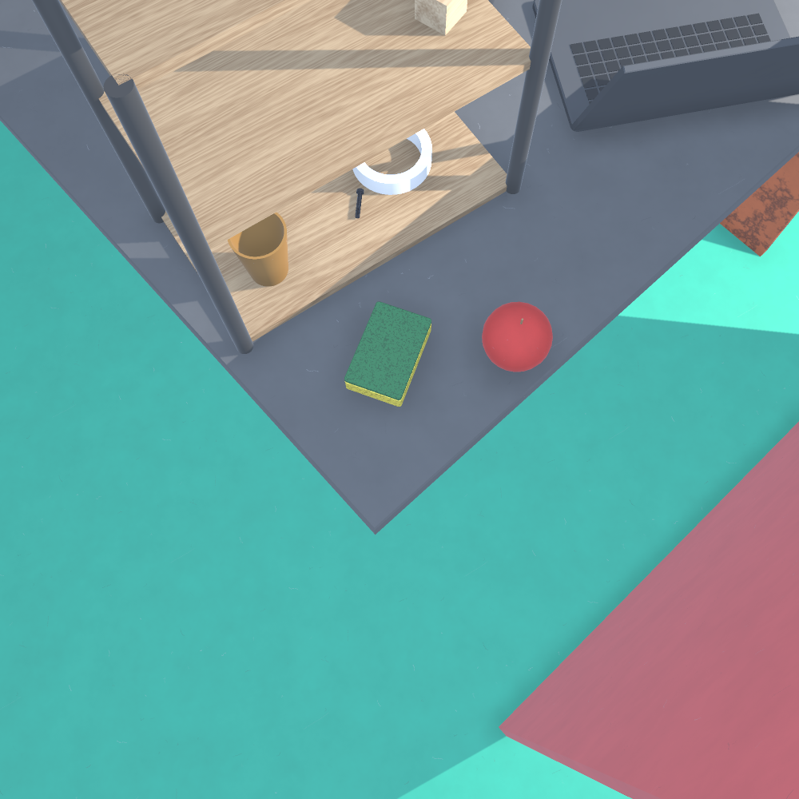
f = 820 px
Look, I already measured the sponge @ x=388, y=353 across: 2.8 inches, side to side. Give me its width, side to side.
2.8 inches

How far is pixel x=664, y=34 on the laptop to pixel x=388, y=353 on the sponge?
approx. 23.6 inches

